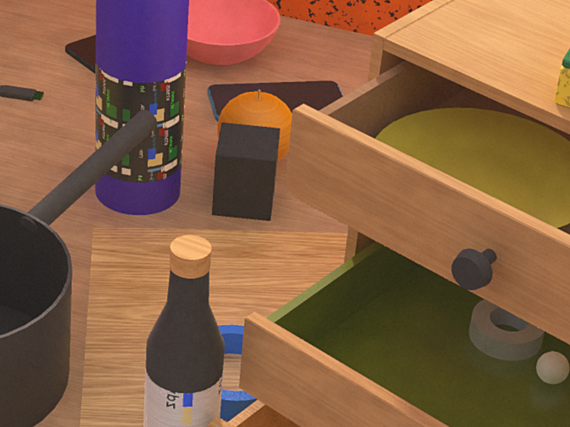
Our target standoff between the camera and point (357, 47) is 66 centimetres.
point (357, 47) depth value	182.5 centimetres
